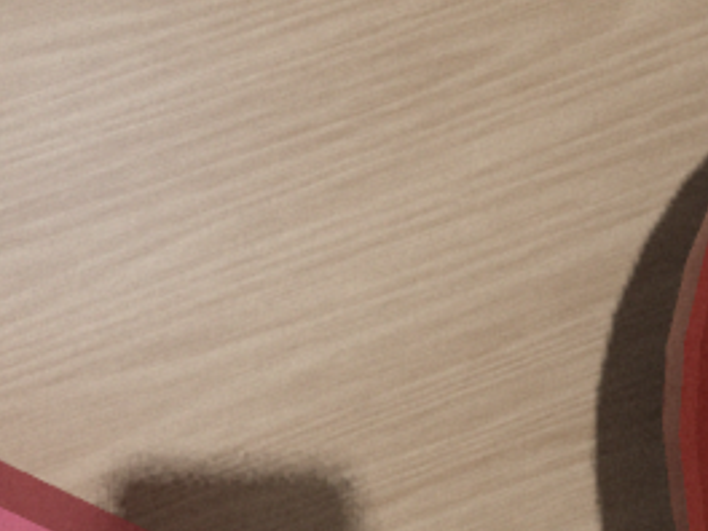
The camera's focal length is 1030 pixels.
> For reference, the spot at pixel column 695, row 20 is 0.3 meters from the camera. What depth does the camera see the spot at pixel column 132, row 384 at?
0.26 meters.
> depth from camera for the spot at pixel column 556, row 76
0.29 meters.
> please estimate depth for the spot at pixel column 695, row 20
0.3 meters.
